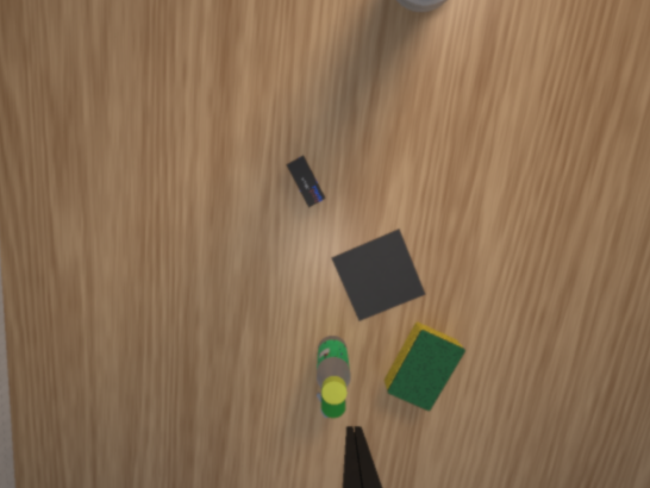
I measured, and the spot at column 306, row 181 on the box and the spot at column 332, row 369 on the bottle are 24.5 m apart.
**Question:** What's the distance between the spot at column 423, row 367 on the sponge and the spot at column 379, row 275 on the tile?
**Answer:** 14.4 centimetres.

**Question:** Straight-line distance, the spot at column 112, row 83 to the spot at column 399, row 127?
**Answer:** 39.2 centimetres.

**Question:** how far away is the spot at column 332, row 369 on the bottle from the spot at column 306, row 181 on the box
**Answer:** About 24.5 centimetres, going by the photo. Is 24.5 m a typo?

